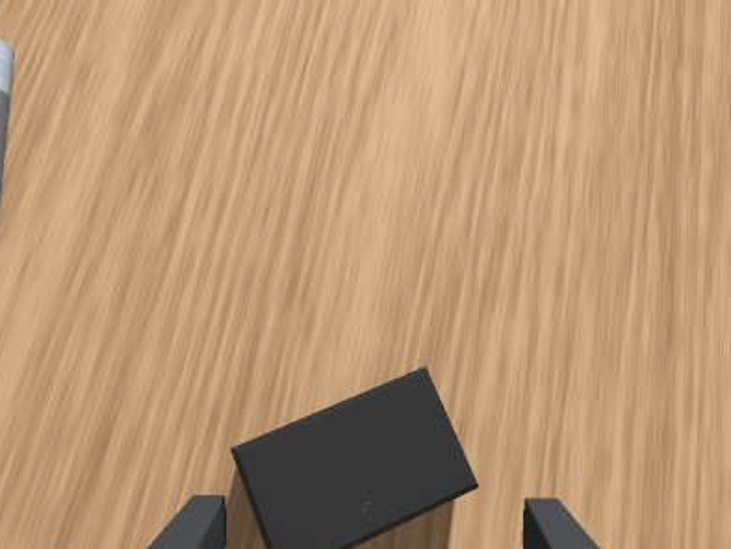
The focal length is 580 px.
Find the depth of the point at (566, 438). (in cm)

14.4 cm.

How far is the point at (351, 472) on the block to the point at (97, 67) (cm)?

12.8 cm.

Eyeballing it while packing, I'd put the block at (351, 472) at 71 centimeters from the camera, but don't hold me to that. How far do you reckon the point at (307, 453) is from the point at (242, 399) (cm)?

2.9 cm.

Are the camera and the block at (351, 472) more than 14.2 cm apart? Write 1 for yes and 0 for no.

0

